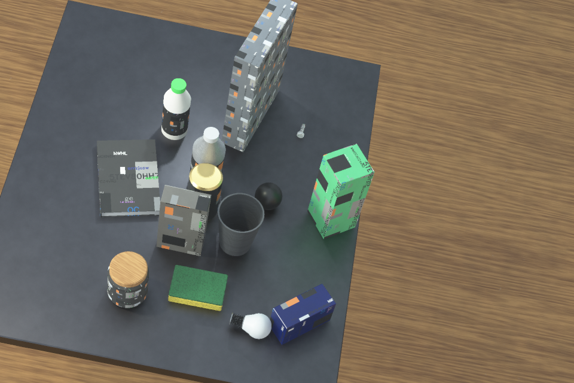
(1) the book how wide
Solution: 12 cm
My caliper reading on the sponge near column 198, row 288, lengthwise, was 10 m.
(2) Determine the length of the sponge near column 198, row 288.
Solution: I think there's been a mix-up: it looks like 10 cm, not 10 m.
